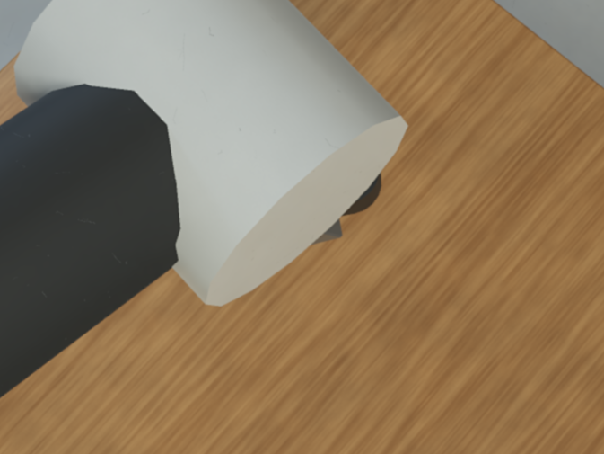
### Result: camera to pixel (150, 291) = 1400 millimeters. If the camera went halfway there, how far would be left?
700 millimeters.

